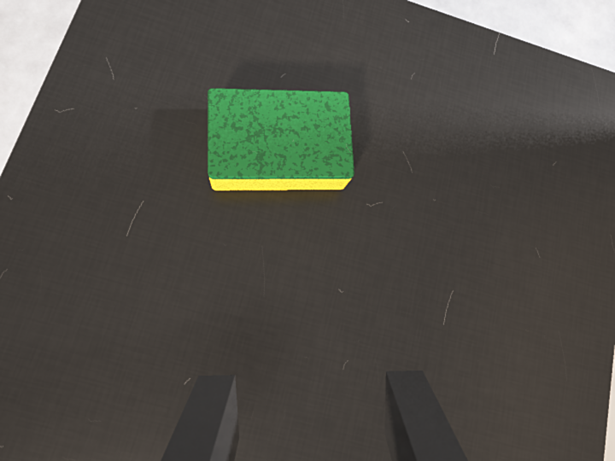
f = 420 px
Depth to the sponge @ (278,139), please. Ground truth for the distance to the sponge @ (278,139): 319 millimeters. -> 319 millimeters
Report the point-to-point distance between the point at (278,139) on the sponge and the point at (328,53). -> 117 millimeters
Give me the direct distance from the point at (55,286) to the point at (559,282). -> 414 millimeters
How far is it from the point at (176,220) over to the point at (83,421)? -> 158 millimeters
